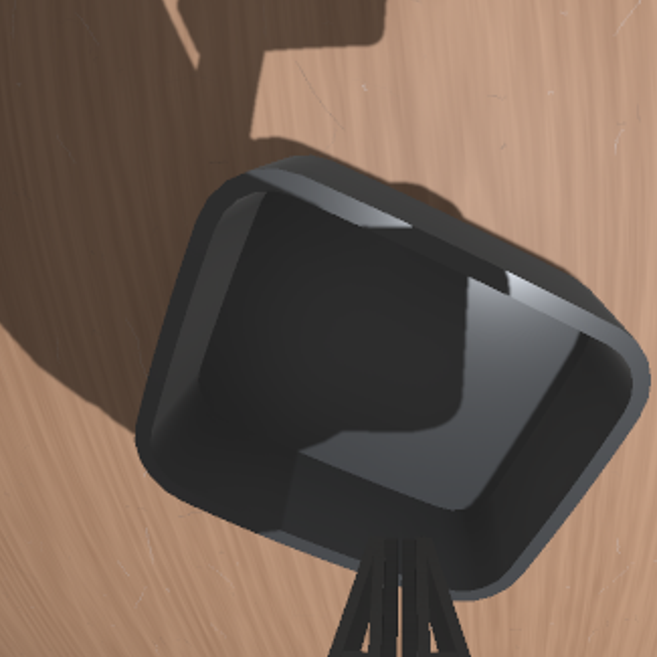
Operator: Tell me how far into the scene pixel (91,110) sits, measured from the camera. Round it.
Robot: 18 centimeters
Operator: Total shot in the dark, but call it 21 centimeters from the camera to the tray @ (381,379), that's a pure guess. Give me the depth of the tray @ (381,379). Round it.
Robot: 20 centimeters
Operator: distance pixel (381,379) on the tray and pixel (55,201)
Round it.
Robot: 13 centimeters
